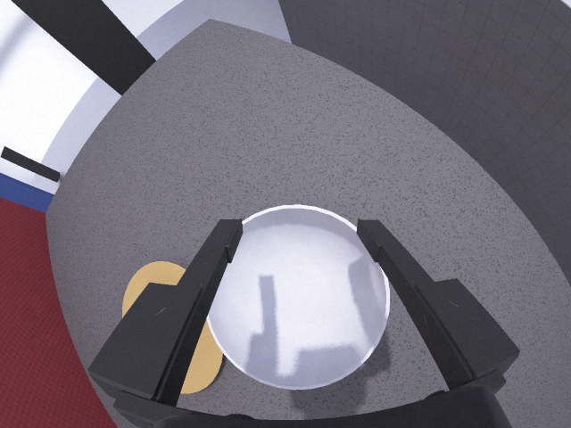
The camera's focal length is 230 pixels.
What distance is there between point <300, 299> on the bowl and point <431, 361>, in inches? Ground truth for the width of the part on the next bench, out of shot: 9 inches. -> Roughly 6.6 inches.
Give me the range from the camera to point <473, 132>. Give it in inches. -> I'd say 16.3 inches.
